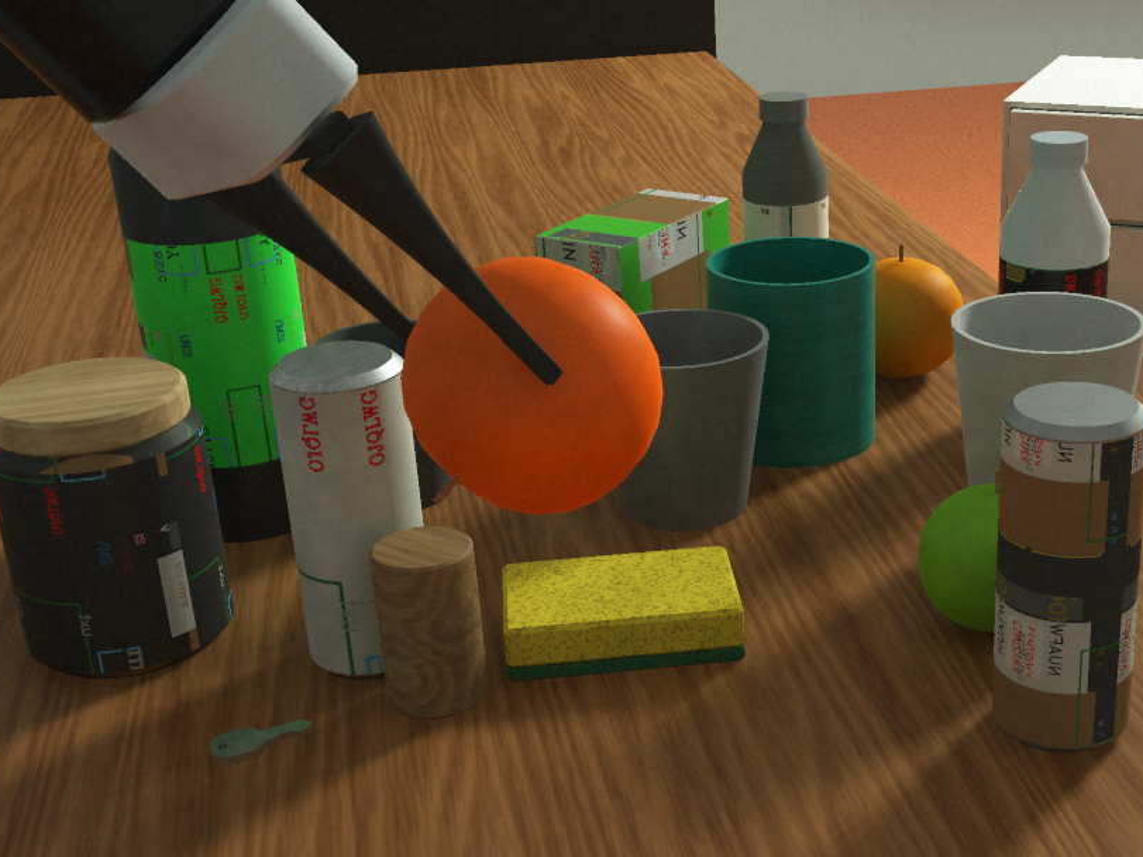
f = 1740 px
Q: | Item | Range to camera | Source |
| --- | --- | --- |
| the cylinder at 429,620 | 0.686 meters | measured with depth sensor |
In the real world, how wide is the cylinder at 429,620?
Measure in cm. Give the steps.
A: Distance ≈ 68.6 cm, as given
Endpoints: (379, 628), (480, 616)
Size in pixels = √((480 − 379)² + (628 − 616)²) = 102 px
Real size = distance × size in pixels ÷ focal length = 68.6 × 102 ÷ 1740 = 4.0 cm
